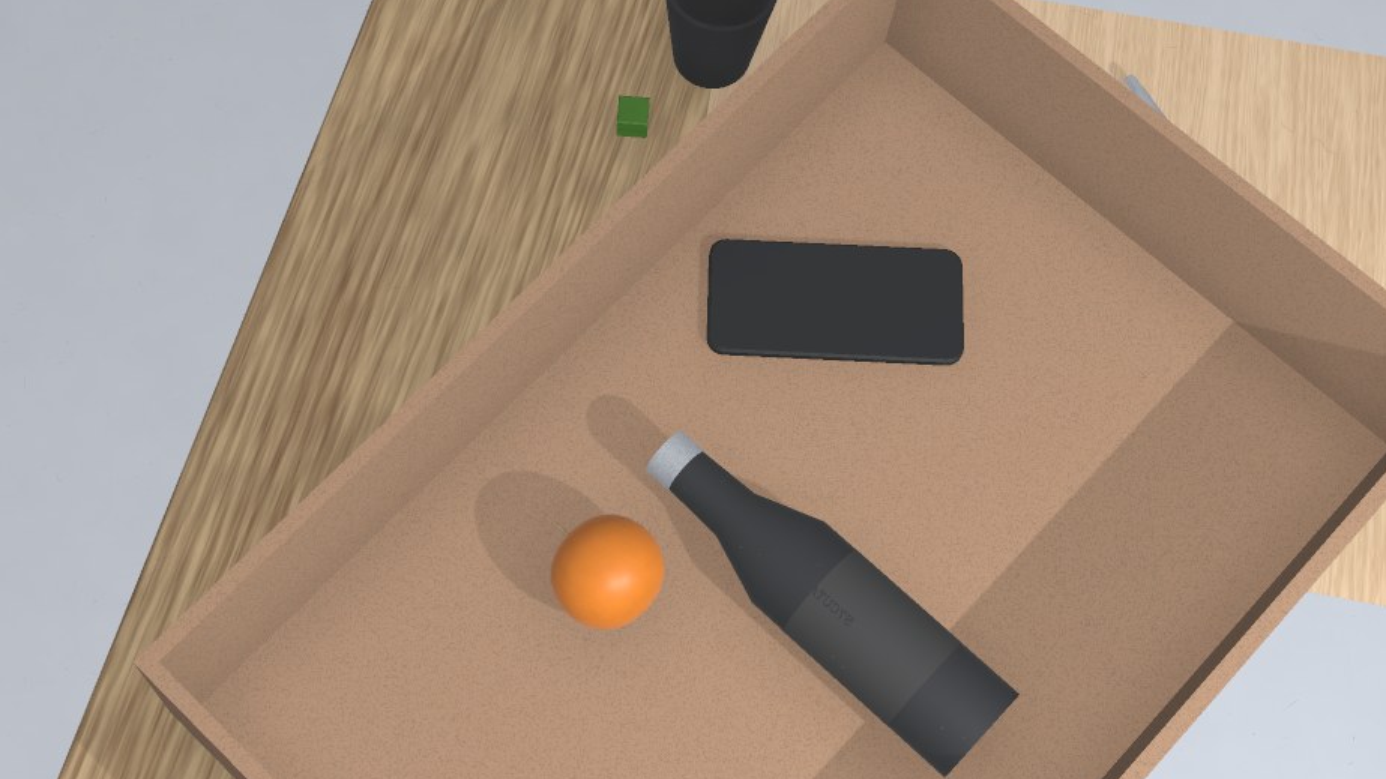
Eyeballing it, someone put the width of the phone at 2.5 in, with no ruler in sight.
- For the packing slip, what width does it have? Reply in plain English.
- The true width of the phone is 2.8 in.
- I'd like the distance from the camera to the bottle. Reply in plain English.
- Seen from the camera, the bottle lies at a depth of 46 in.
